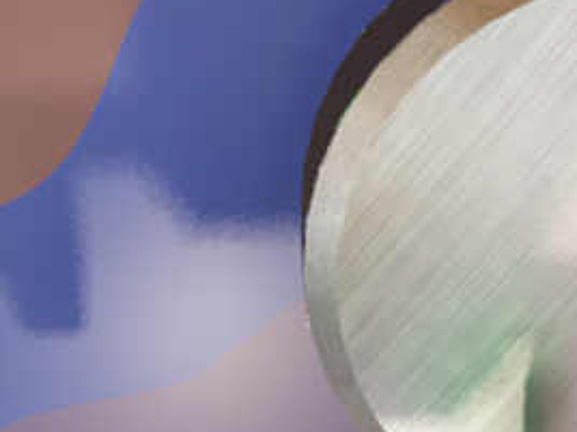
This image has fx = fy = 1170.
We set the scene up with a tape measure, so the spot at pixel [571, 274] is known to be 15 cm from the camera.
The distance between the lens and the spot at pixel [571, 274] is 15 cm.
